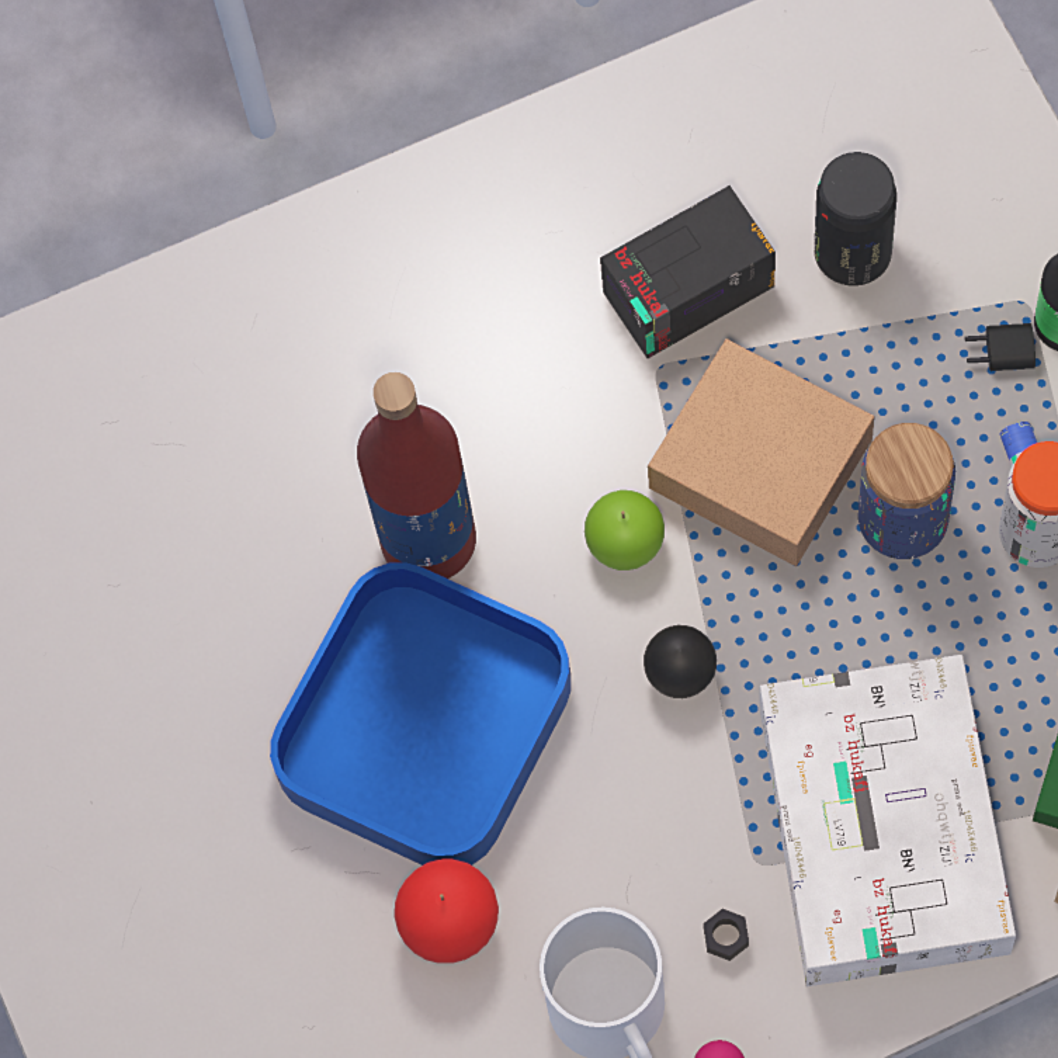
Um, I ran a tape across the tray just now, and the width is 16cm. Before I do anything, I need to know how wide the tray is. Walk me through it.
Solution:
Real size ≈ 16.0 cm (as stated)
There's nothing to calculate: the width is 16.0 cm.
